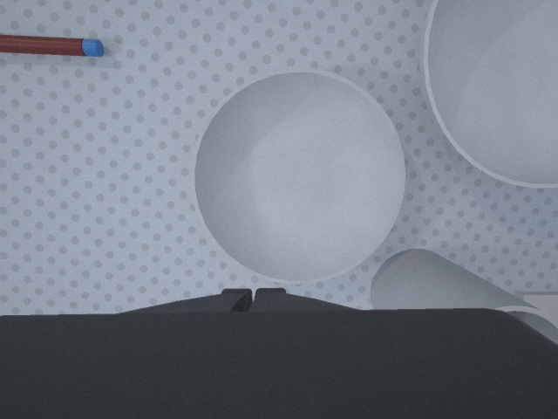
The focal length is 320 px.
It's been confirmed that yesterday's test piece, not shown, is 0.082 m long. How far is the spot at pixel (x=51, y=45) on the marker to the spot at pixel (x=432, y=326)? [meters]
~0.305 m
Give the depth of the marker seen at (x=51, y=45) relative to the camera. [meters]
~0.24 m
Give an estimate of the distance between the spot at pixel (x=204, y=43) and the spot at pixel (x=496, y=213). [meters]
~0.288 m
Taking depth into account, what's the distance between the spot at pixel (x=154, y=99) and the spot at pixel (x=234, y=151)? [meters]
~0.077 m
